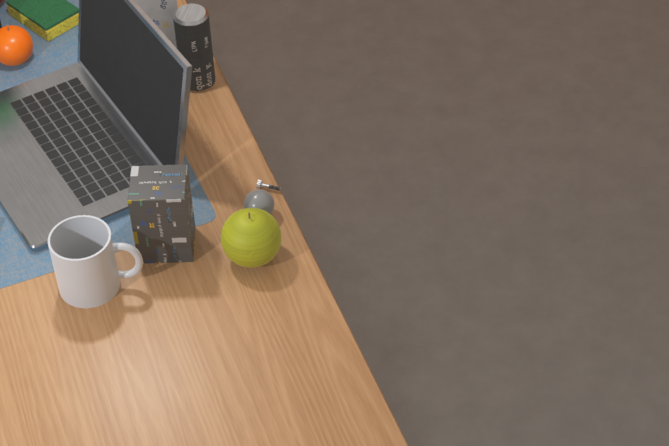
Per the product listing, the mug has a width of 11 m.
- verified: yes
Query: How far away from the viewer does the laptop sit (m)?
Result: 2.06 m
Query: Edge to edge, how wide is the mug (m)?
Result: That 11 m doesn't fit this picture. I'd estimate 0.12 m.
